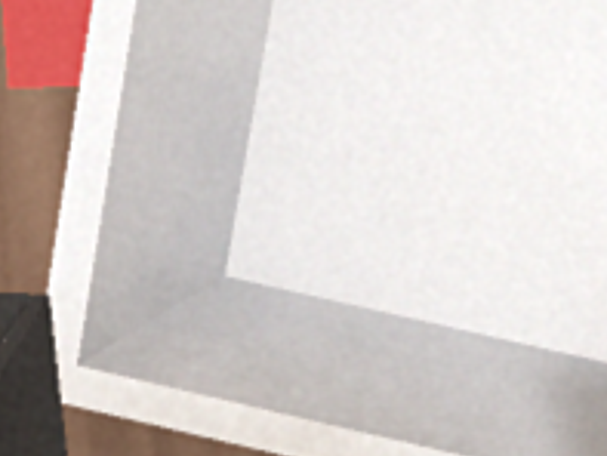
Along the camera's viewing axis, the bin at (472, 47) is 22.4 centimetres out.
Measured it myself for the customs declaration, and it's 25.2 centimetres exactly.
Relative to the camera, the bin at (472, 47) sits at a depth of 25.2 centimetres.
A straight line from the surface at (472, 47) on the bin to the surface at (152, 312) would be 6.1 centimetres long.
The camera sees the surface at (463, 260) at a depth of 25.7 centimetres.
